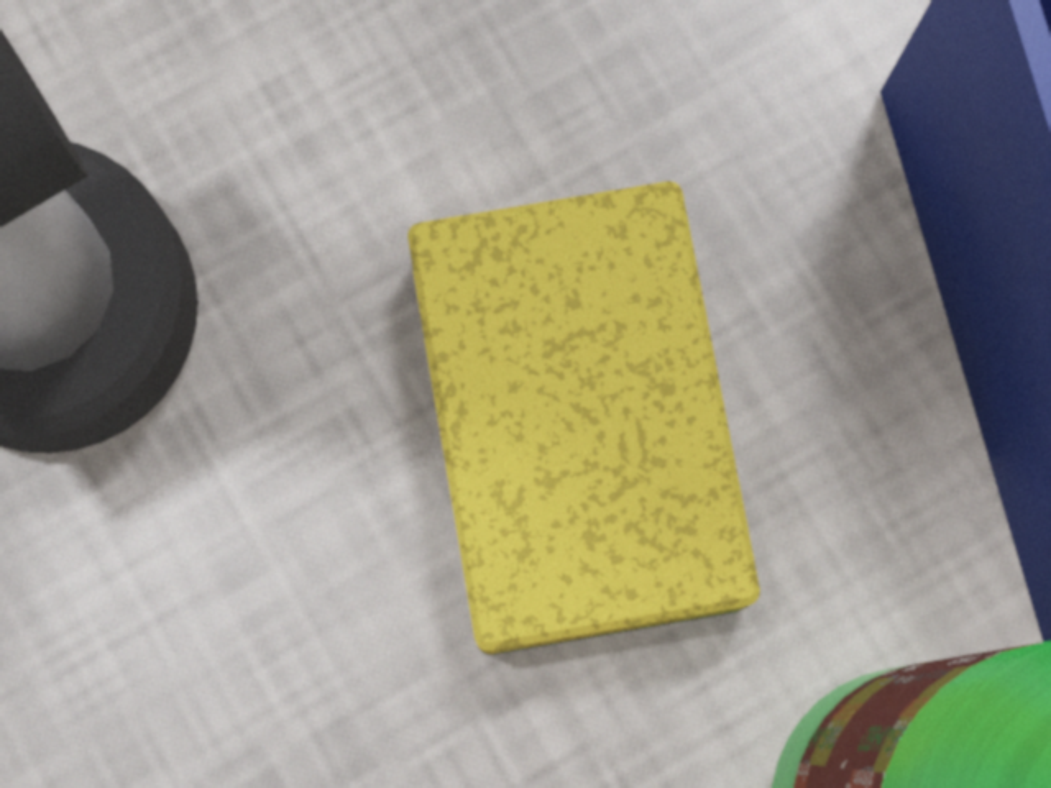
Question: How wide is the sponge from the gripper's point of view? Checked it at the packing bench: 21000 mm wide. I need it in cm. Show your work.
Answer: 21000 mm can't be right, so I'll go by the picture.
Depth ≈ 48.6 cm
Edges: (442, 440), (721, 394)
Size in pixels = sqrt((721 - 442)^2 + (440 - 394)^2) = 283 px
Focal length ≈ 1890 px
Real size = depth * size in pixels / focal length = 48.6 * 283 / 1890 = 7.3 cm
